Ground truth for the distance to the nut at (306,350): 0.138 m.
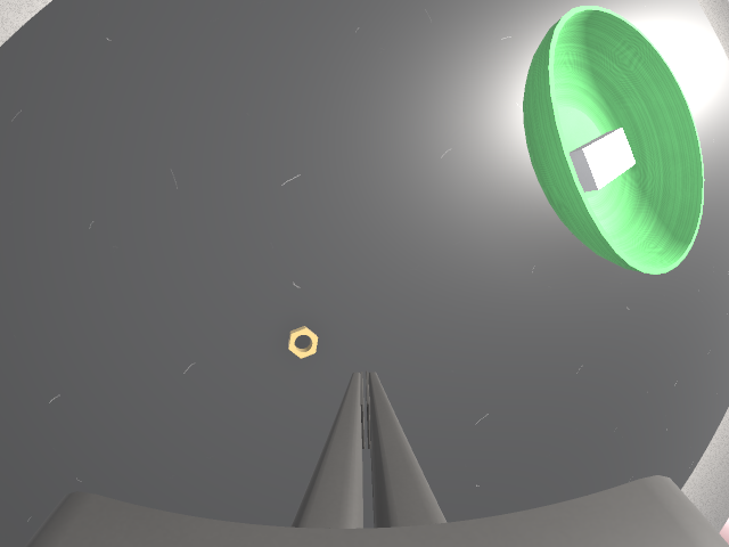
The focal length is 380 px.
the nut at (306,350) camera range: 0.138 m
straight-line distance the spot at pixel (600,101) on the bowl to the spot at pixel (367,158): 0.145 m
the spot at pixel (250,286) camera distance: 0.136 m
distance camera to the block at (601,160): 0.158 m
